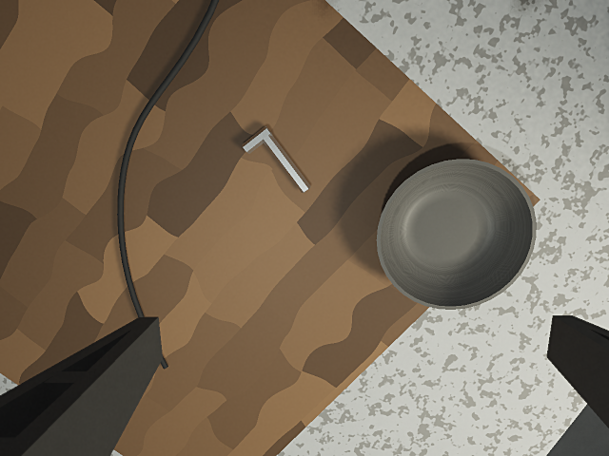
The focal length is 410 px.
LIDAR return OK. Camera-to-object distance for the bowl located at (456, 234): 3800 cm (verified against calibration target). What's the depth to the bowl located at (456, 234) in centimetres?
About 35.4 cm, going by the photo. Is 3800 cm a typo?
